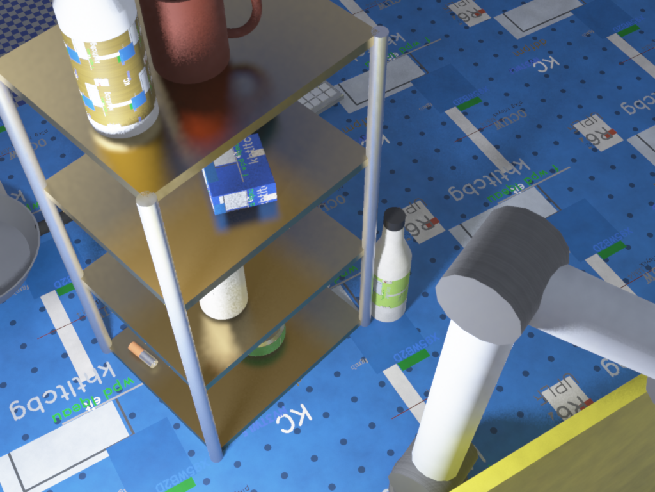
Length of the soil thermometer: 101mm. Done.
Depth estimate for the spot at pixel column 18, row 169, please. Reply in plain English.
1568mm.
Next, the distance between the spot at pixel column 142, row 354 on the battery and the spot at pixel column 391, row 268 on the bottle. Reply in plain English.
About 391mm, straight-line.
